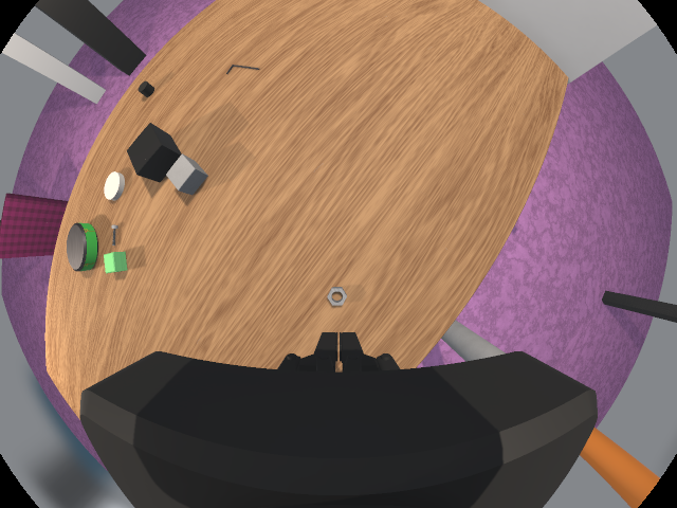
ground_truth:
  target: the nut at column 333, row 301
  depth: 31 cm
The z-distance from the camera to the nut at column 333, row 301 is 31 cm.
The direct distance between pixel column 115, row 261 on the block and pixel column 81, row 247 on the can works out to 11.3 cm.
